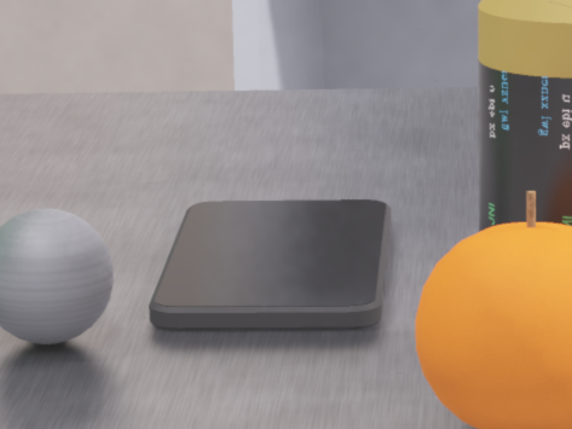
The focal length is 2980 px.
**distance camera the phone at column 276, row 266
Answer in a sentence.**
The distance from the camera to the phone at column 276, row 266 is 1028 mm.

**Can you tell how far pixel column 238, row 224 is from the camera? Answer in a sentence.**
In camera coordinates, pixel column 238, row 224 has a depth of 1091 mm.

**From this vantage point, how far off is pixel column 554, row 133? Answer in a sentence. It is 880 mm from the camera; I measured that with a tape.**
Measured from the camera, pixel column 554, row 133 is 880 mm away.

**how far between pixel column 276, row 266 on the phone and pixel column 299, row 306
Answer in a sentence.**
A straight line from pixel column 276, row 266 on the phone to pixel column 299, row 306 would be 54 mm long.

